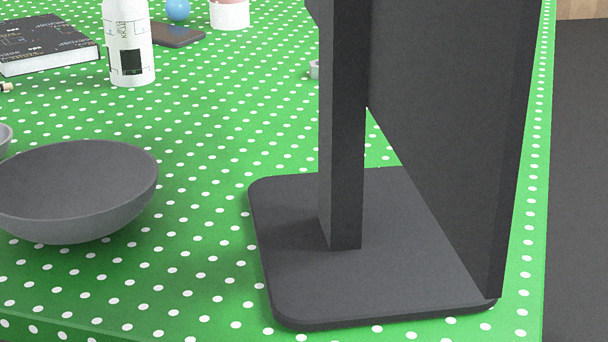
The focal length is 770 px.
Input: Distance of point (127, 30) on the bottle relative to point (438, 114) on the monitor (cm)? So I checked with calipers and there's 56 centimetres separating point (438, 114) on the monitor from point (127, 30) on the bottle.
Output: It comes to 56 centimetres.
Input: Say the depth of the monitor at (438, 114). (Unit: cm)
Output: Depth: 37 centimetres.
